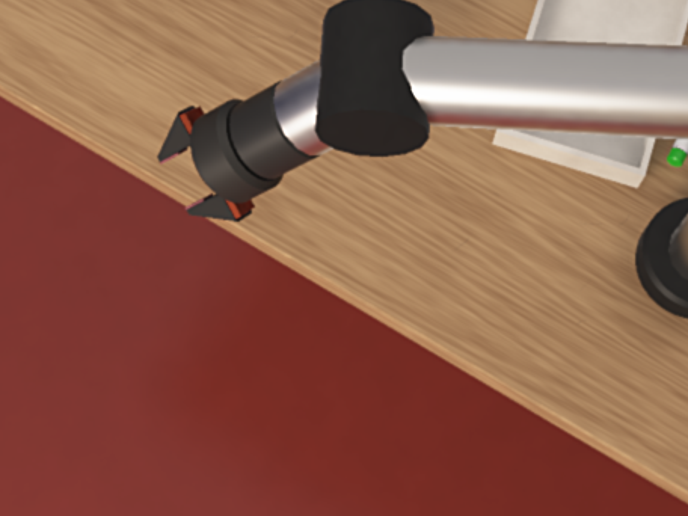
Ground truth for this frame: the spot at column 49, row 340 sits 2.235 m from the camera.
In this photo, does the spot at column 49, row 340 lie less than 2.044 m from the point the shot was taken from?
nope
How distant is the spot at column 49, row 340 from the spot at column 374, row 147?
1.362 m
